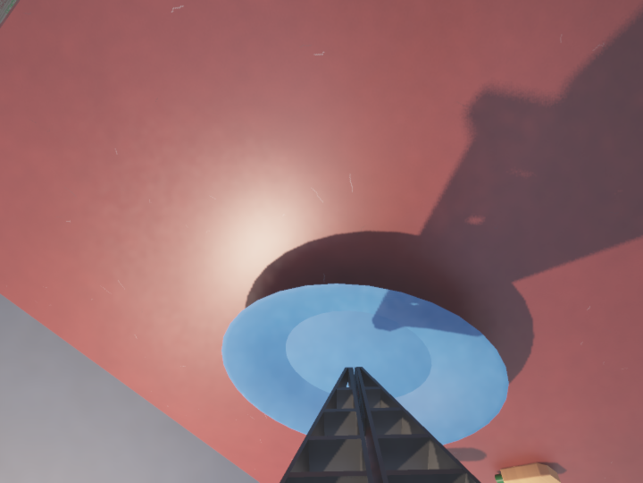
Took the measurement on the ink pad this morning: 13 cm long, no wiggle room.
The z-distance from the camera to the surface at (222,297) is 19 cm.
